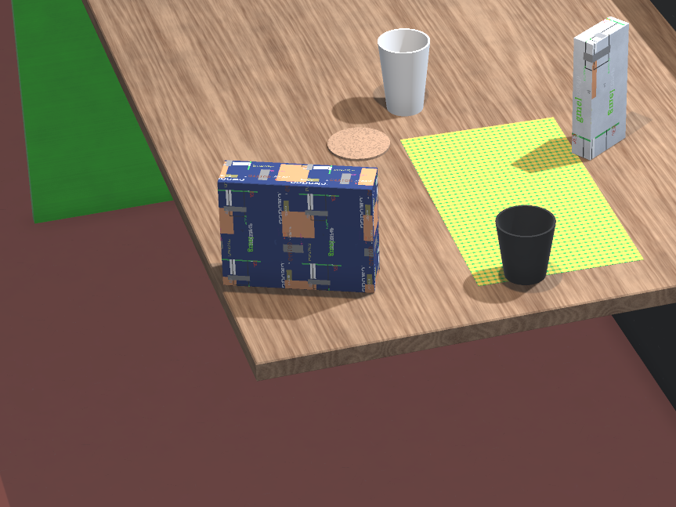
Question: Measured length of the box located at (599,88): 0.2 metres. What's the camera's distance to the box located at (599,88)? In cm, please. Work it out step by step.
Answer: True size: about 20.0 cm (given)
Opposite edges: (597, 155), (601, 21)
Apparent size = sqrt((601 - 597)^2 + (155 - 21)^2) = 134 px
Focal length: about 2810 px
Depth = focal length * true size / apparent size = 2810 * 20.0 / 134 = 419.4 cm
